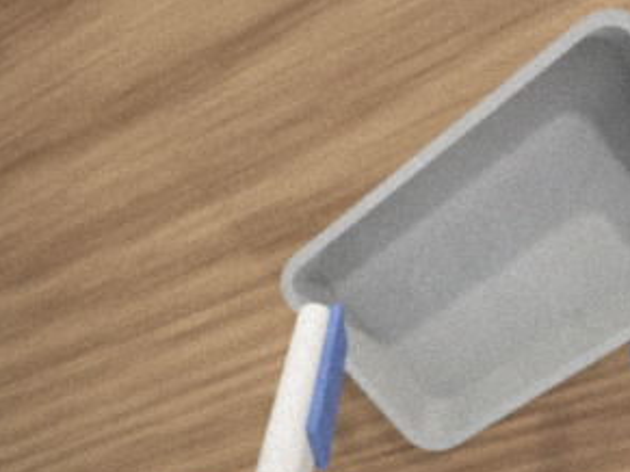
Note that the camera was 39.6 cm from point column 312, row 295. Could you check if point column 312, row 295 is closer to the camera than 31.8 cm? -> no
